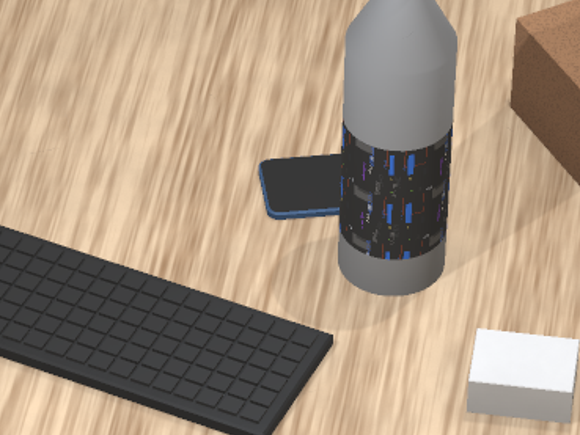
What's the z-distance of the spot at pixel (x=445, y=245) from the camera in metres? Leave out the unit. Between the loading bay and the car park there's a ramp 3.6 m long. 3.29
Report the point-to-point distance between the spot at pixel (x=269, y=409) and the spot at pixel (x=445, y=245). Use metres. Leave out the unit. 0.23
